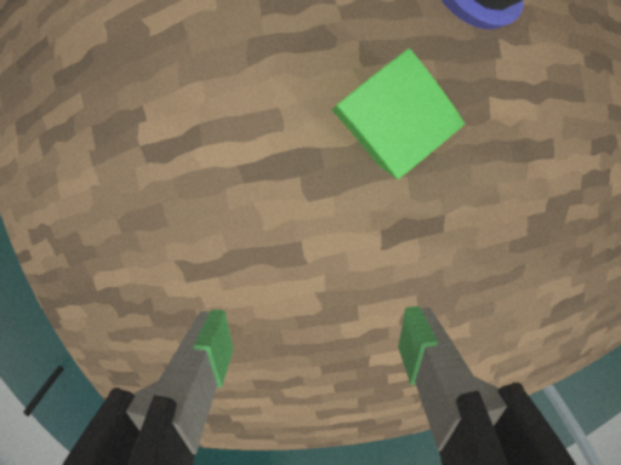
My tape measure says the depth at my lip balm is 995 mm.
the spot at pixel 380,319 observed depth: 292 mm
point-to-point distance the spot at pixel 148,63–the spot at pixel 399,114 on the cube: 216 mm
